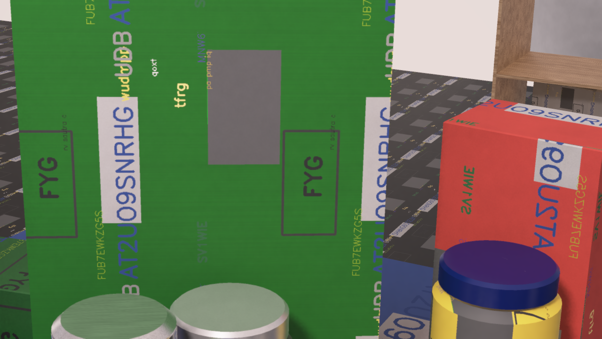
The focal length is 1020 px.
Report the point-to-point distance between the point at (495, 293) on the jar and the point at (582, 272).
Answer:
91 mm.
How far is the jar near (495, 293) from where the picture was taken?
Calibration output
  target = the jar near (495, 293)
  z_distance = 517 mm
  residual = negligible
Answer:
517 mm.
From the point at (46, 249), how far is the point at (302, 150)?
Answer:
138 mm.
